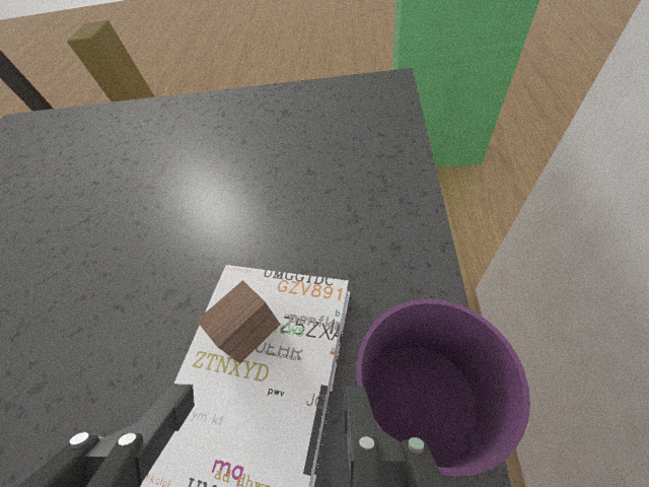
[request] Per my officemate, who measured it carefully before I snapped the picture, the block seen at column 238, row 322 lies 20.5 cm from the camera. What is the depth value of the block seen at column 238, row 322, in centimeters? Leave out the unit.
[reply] 20.5
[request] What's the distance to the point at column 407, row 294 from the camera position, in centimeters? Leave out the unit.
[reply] 26.7
